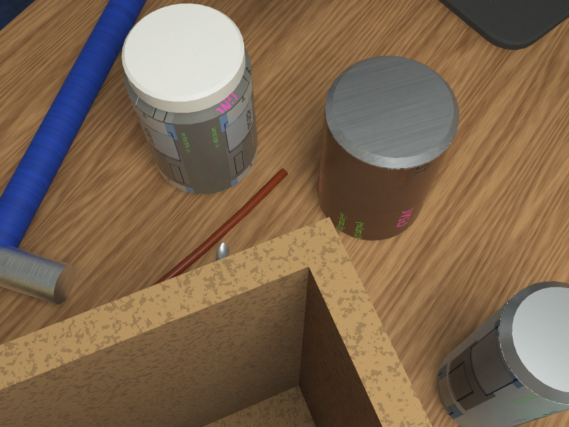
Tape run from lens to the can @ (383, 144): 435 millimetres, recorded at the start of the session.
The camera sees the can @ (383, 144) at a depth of 435 millimetres.
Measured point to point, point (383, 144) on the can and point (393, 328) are 174 millimetres apart.
